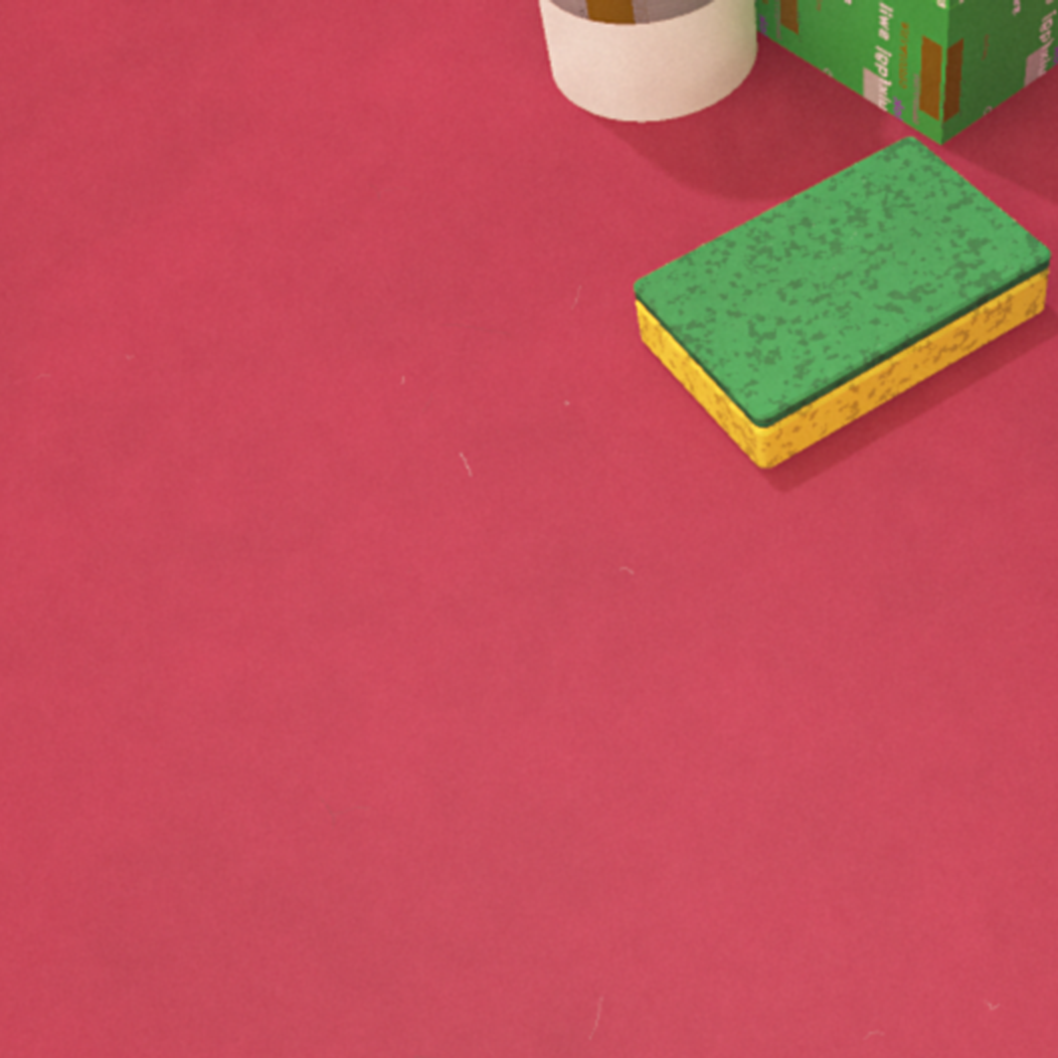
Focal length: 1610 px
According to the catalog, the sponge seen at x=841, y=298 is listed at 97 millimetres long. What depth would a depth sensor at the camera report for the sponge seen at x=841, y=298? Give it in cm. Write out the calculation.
Physical size ≈ 9.7 cm (from the question)
Opposite edges: (685, 384), (995, 205)
Size in pixels = √((995 - 685)² + (384 - 205)²) = 358 px
Depth = focal length · physical size / size in pixels = 1610 · 9.7 / 358 = 43.6 cm
